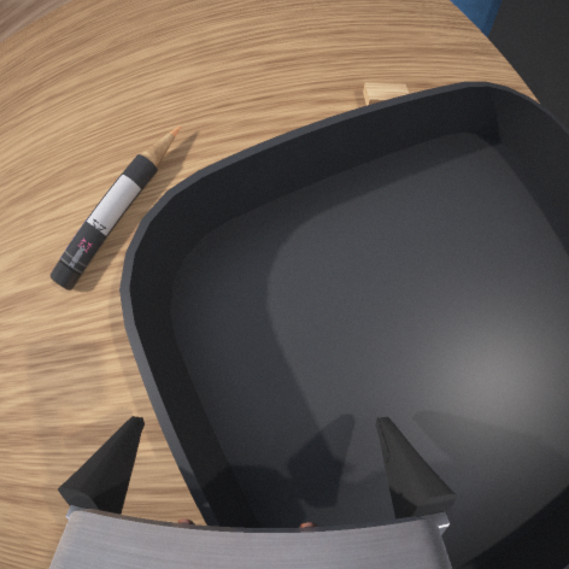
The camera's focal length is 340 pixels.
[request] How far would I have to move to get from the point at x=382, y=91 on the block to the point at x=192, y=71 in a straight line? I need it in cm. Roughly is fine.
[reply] About 15 cm apart.
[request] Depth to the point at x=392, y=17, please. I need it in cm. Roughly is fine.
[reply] About 25 cm from the camera.
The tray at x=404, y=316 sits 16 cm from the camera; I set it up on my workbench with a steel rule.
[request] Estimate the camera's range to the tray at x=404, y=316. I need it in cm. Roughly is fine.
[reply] It's 16 cm, as stated.
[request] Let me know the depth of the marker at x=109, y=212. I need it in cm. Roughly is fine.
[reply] That's 18 cm.
